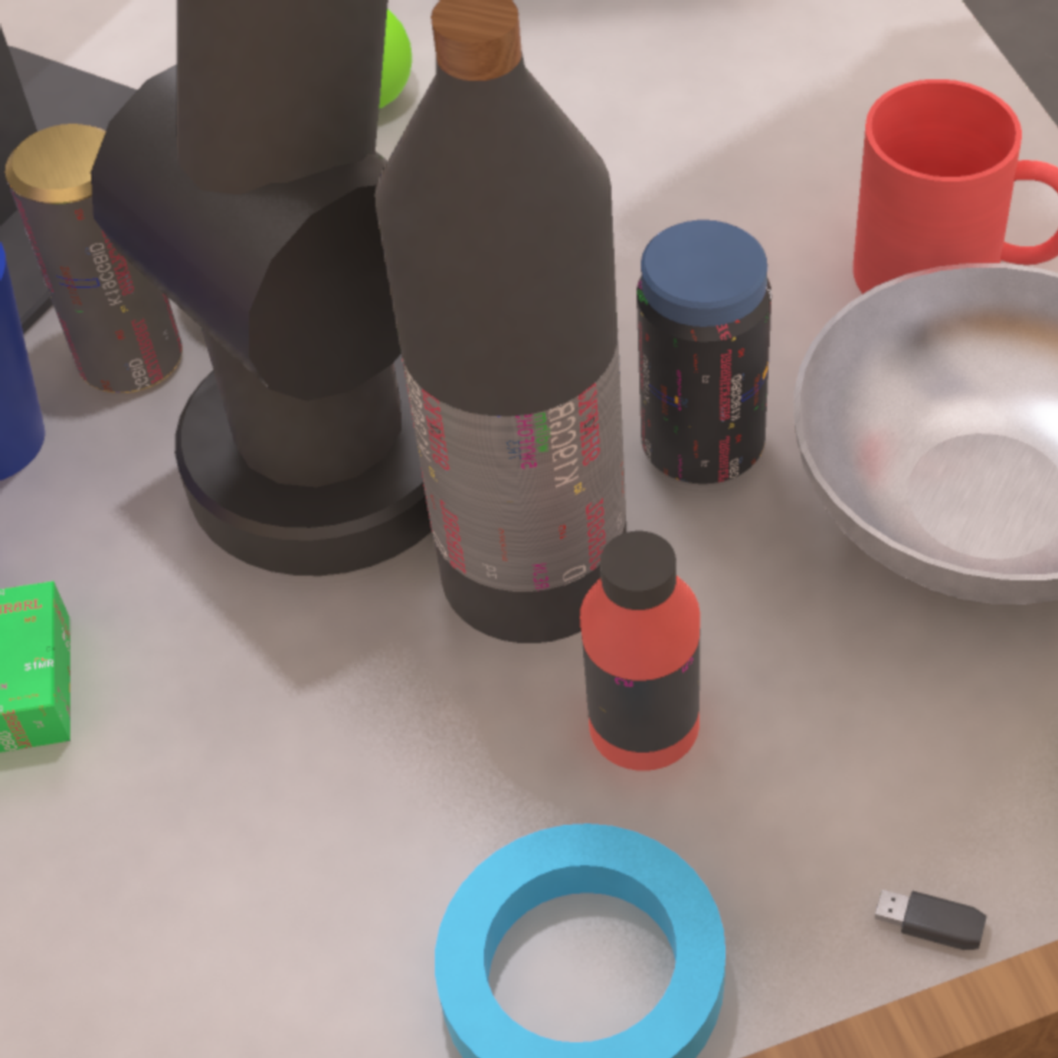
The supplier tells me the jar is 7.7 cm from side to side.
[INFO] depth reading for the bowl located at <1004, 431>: 122.9 cm
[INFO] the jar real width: 7.7 cm
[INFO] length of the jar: 16.7 cm
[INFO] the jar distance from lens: 110 cm
